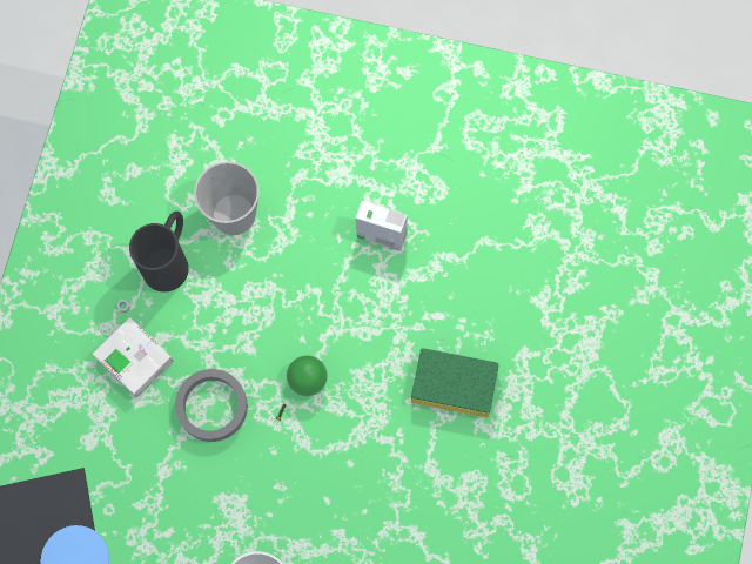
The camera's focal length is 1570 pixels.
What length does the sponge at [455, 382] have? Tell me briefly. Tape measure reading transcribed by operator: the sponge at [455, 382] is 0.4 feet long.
0.4 feet.
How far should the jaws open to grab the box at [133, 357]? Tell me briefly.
0.3 feet wide.
